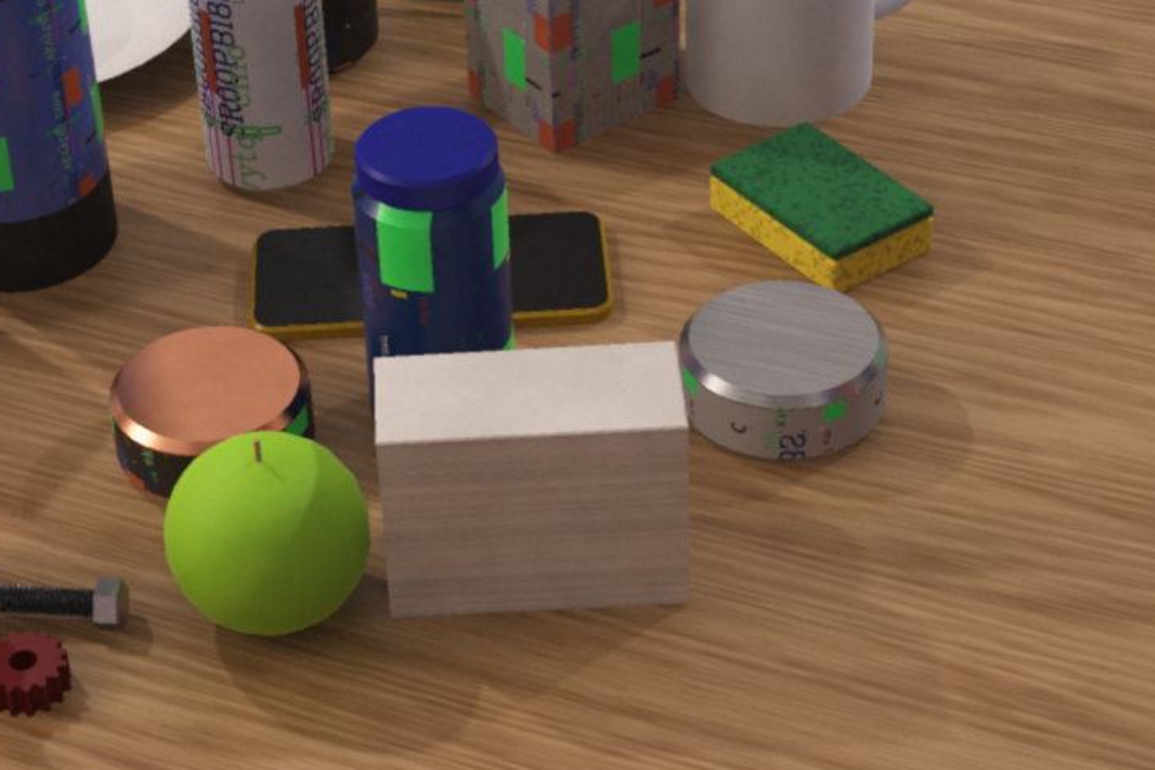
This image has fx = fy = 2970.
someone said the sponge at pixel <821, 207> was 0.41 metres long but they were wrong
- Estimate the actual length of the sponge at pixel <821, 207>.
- 0.092 metres
